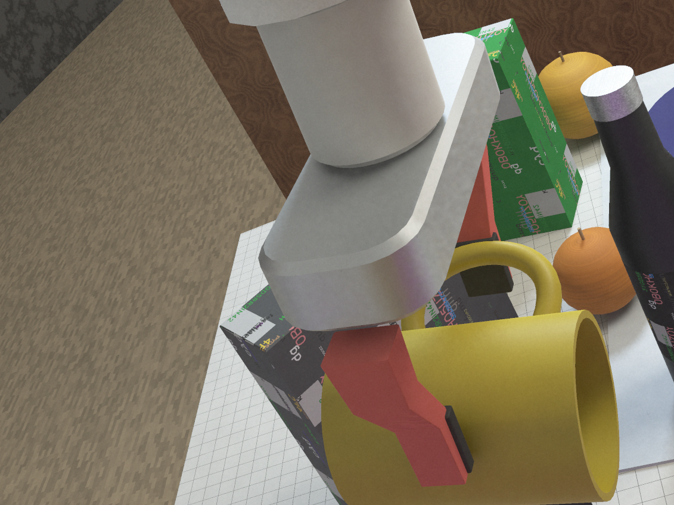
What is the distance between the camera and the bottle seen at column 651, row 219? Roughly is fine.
0.64 meters
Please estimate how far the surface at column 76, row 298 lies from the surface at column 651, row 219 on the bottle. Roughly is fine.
2.5 meters
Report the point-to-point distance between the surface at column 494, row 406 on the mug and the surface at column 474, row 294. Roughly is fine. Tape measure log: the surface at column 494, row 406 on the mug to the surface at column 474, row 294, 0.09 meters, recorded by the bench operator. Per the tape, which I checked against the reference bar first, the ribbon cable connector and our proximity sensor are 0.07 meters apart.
0.09 meters
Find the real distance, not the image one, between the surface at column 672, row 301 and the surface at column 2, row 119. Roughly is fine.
4.34 meters
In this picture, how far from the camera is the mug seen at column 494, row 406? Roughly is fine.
0.39 meters
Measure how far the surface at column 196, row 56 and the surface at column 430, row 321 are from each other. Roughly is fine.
3.6 meters
